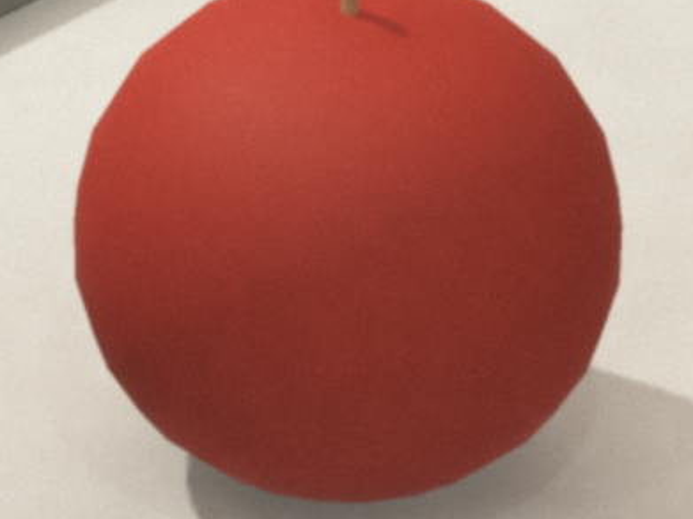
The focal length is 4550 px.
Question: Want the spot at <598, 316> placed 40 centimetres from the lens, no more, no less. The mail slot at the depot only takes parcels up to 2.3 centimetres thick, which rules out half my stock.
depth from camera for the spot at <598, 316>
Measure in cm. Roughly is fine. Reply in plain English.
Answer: Somewhere near 68 centimetres.

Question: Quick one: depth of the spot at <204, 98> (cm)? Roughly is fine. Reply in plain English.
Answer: I'd say 67 centimetres.

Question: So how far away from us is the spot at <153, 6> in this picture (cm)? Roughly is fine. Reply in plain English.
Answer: It's about 84 centimetres away.

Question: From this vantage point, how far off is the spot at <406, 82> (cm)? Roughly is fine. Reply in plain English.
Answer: About 66 centimetres from the camera.

